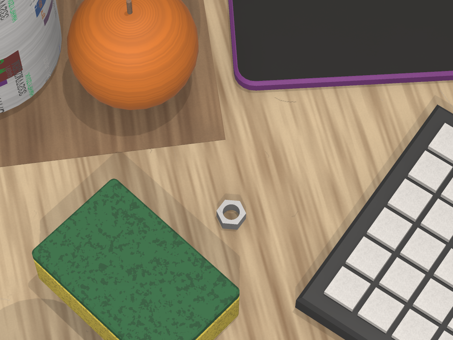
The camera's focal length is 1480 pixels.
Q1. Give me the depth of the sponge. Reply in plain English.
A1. Approximately 693 millimetres.

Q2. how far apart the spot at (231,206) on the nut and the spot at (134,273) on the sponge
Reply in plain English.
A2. 71 millimetres or so.

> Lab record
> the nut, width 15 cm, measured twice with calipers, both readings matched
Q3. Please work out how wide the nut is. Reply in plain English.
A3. I think there's been a mix-up: it looks like 15 millimetres, not 15 cm.

